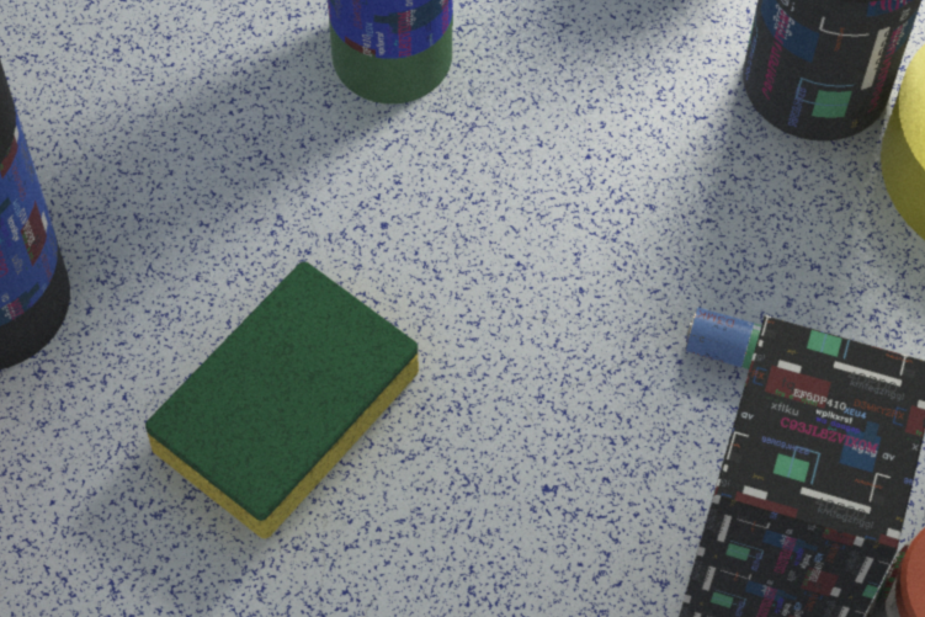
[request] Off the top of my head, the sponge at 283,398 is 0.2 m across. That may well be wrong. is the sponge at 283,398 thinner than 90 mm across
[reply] Yes
